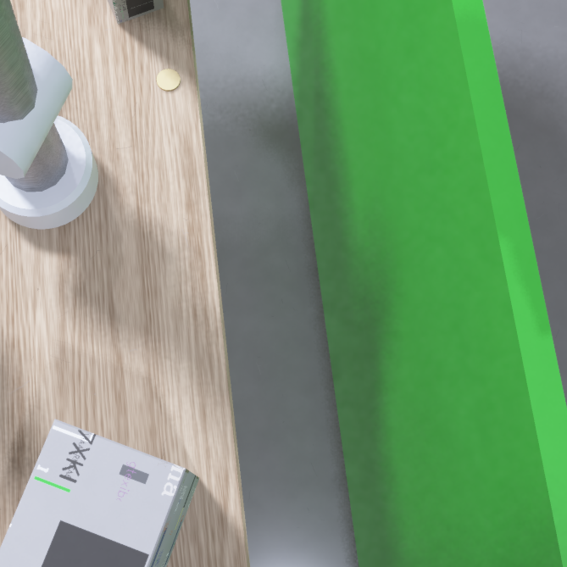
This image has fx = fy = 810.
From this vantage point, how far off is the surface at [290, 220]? About 50.5 inches
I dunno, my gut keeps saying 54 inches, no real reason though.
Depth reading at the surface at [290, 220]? About 50.5 inches
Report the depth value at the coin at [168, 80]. About 24.2 inches
